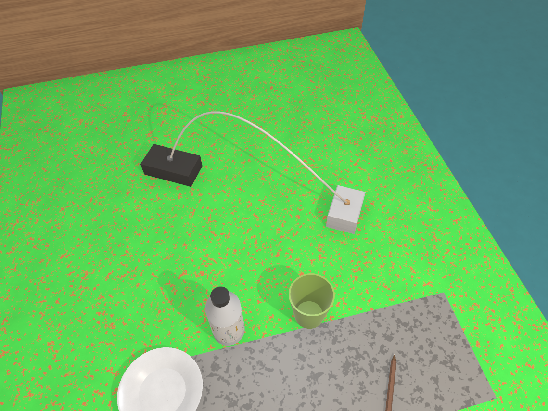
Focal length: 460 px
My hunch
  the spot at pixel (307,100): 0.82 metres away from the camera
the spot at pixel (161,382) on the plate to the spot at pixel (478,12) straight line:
2.73 metres.
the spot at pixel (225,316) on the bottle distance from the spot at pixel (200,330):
0.13 metres.
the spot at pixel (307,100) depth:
1.21 metres.
